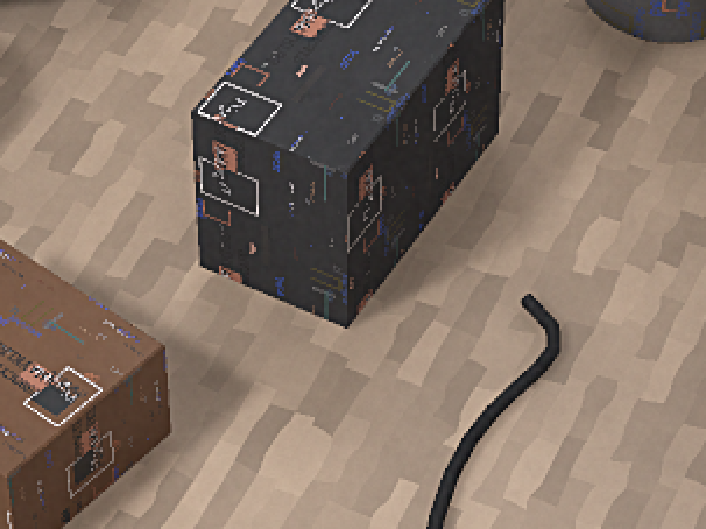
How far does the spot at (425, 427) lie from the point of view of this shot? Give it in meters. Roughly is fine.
1.05
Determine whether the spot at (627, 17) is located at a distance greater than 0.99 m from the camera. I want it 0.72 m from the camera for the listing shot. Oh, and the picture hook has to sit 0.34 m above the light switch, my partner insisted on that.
Yes.
